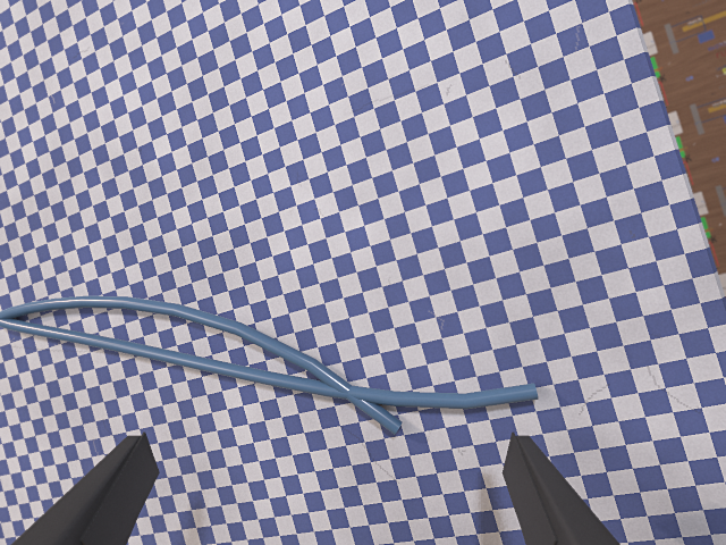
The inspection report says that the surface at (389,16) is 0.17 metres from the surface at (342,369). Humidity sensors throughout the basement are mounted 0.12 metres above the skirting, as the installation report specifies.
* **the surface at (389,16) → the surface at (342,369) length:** 0.17 metres
